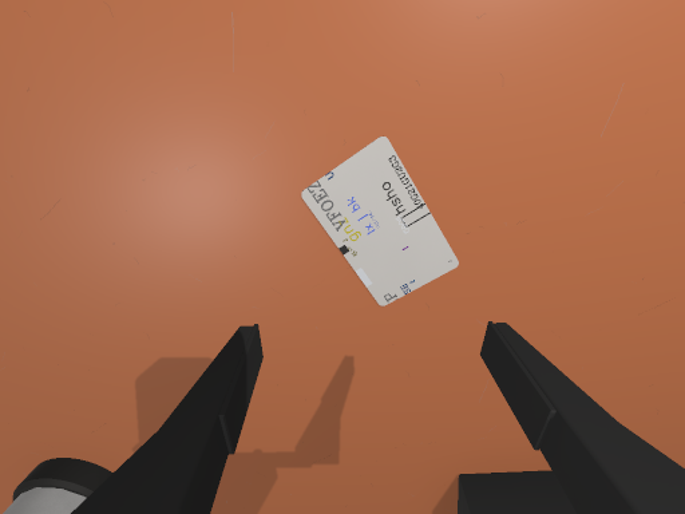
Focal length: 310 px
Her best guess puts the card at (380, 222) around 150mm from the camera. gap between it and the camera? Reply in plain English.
Somewhere near 171mm.
